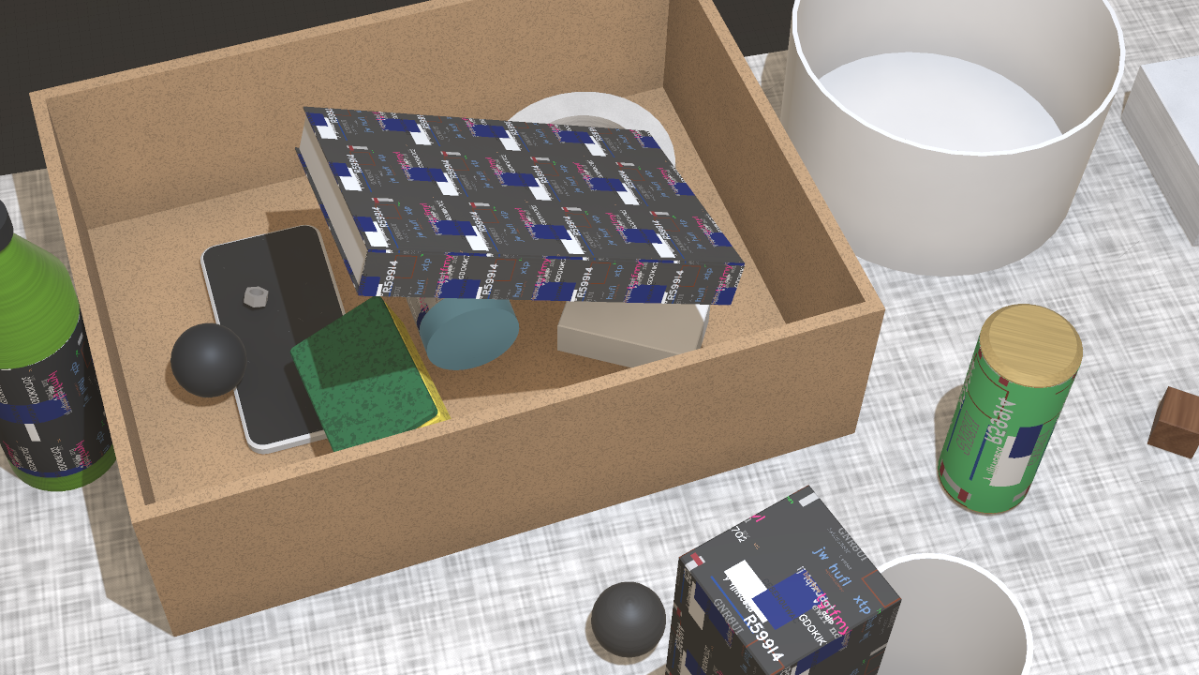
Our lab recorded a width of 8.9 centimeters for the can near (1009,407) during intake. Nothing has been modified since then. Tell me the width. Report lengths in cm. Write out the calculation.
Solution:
True span = 8.9 cm (given)
So the width is 8.9 cm.
